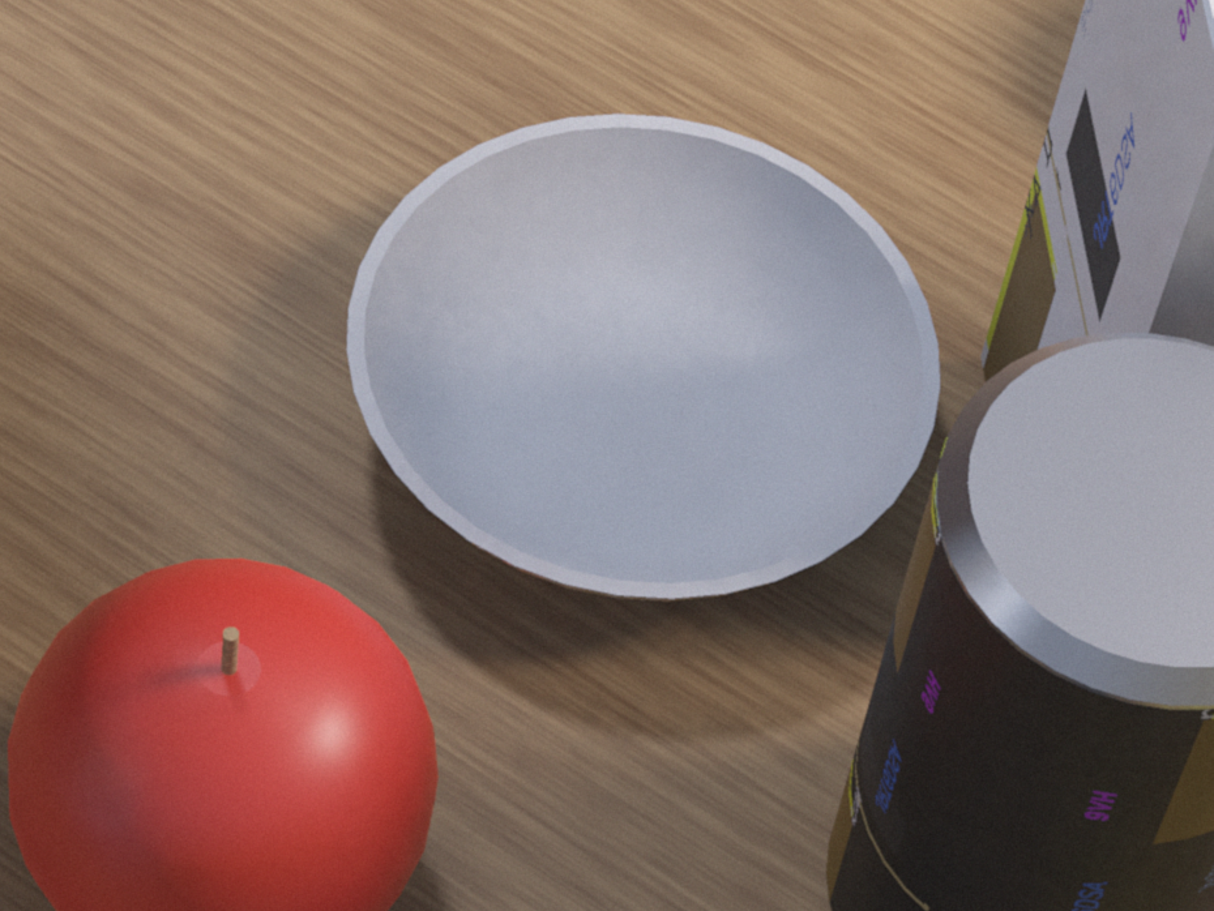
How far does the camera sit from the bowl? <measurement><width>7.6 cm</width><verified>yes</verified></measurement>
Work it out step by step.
Physical size: about 7.6 cm (from the question)
Edge pixels: (351, 299), (934, 416)
Size in pixels = sqrt((934 - 351)^2 + (416 - 299)^2) = 595 px
Focal length: about 4380 px
Depth = focal length * physical size / size in pixels = 4380 * 7.6 / 595 = 55.9 cm
